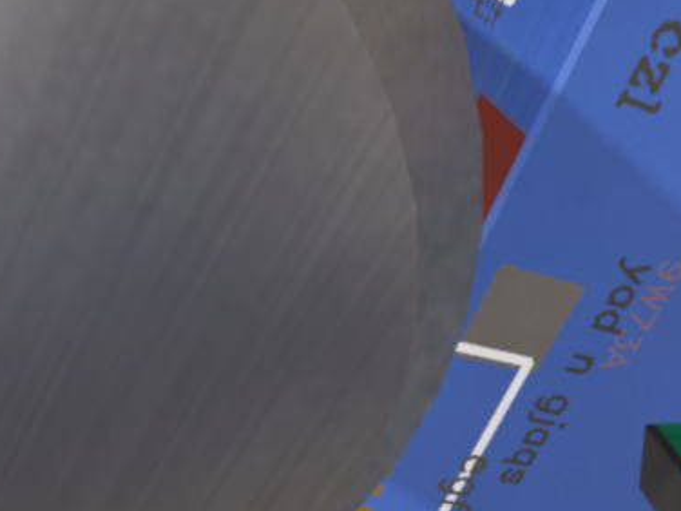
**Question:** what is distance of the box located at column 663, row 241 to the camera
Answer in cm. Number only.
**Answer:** 10.8

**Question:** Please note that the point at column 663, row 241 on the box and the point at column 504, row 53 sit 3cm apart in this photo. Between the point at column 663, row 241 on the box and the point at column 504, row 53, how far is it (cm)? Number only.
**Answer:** 3

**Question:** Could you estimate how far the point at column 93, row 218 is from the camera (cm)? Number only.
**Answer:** 2.6

